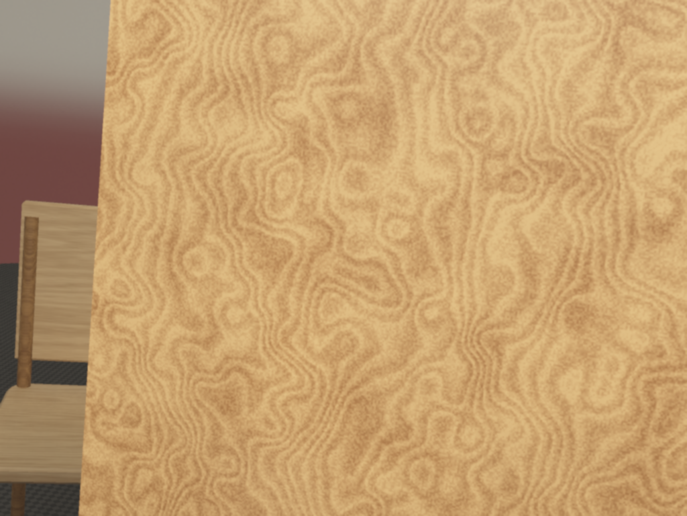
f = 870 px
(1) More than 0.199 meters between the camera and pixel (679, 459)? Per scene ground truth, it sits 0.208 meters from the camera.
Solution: yes
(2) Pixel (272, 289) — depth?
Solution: around 0.229 meters
